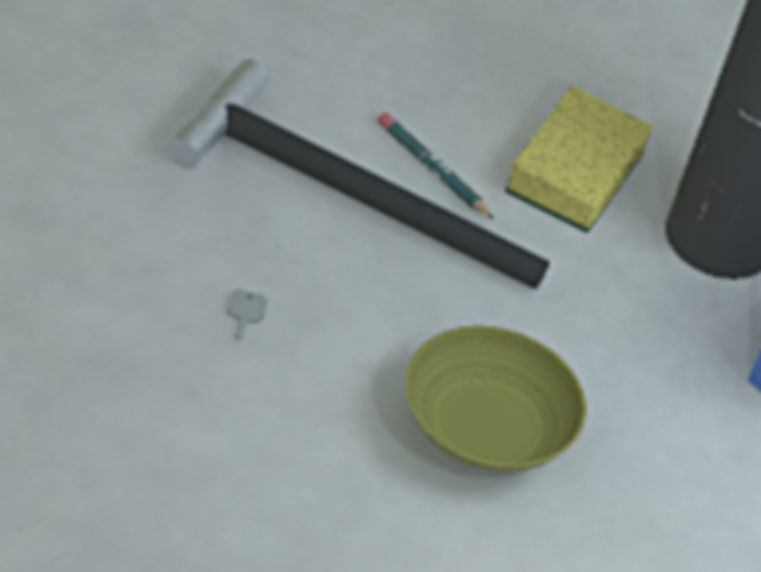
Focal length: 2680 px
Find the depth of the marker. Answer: 204 centimeters
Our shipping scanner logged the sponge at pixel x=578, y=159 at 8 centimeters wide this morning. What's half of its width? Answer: 4 centimeters
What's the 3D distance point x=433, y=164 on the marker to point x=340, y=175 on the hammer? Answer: 9 centimeters
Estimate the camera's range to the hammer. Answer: 206 centimeters
